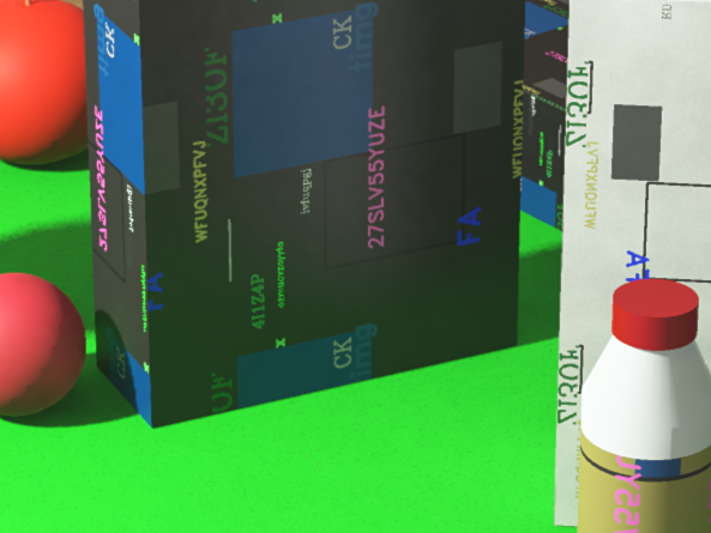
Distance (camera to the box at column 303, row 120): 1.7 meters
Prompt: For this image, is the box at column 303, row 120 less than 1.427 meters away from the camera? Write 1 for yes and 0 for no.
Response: 0

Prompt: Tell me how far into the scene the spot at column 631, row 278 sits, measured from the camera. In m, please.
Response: 1.584 meters

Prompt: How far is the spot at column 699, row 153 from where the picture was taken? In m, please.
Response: 1.552 meters

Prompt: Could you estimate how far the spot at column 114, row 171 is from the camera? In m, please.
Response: 1.71 meters

